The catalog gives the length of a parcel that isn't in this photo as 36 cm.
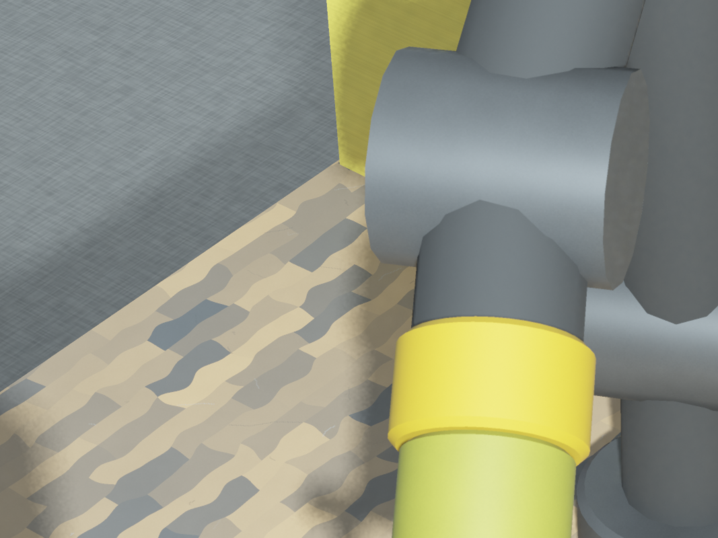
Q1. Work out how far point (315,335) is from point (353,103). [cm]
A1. 17 cm

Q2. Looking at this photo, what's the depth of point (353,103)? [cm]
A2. 172 cm

